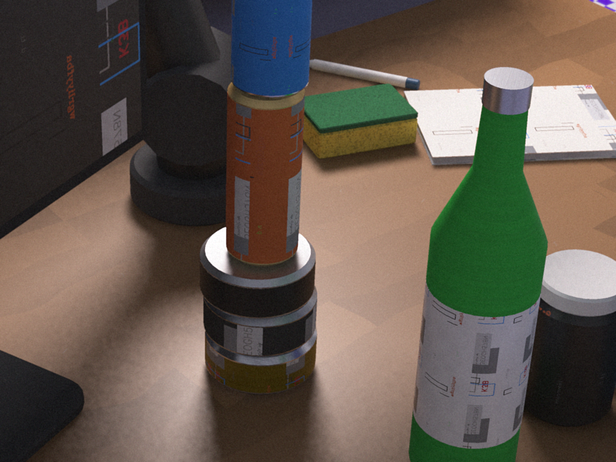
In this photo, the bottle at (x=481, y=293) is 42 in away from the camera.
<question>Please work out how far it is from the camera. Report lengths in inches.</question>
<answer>42 in.</answer>
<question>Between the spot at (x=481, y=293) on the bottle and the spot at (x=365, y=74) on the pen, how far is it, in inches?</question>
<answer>28.8 in.</answer>
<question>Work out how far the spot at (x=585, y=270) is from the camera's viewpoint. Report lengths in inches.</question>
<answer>47.4 in.</answer>
